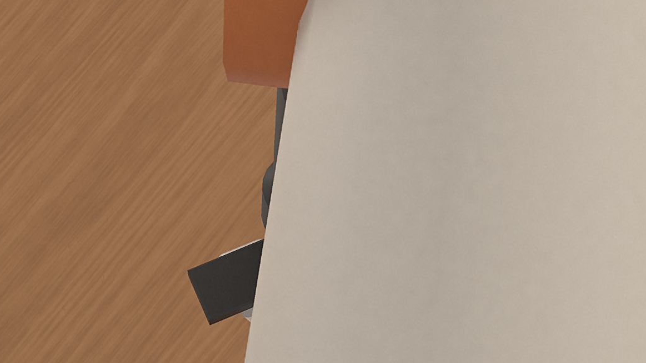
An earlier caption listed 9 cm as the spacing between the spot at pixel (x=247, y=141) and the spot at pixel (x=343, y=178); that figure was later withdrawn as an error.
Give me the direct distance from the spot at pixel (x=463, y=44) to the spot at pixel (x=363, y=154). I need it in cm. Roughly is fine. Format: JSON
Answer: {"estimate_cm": 2}
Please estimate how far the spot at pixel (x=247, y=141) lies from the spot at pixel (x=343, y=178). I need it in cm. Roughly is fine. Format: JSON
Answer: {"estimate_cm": 141}
